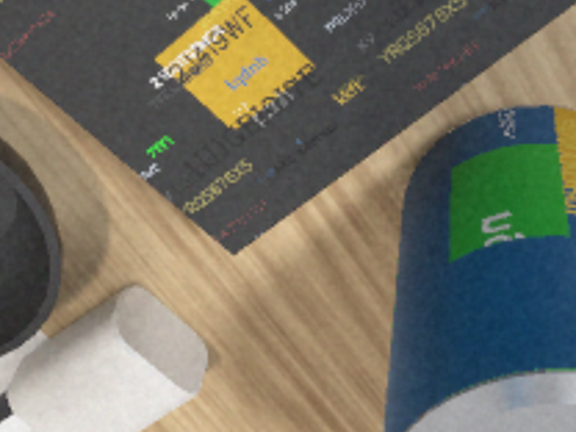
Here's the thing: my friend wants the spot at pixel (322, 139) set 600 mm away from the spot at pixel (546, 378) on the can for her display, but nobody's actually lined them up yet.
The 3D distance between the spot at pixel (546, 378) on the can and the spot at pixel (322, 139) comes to 88 mm.
